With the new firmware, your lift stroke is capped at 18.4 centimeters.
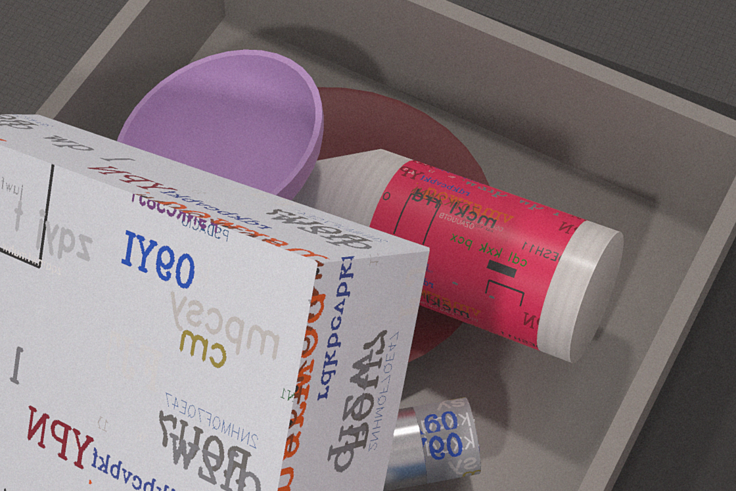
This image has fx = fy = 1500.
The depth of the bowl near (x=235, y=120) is 69.9 centimeters.
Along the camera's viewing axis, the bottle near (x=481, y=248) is 63.5 centimeters out.
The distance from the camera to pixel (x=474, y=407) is 68.2 centimeters.
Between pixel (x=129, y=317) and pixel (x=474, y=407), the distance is 23.5 centimeters.
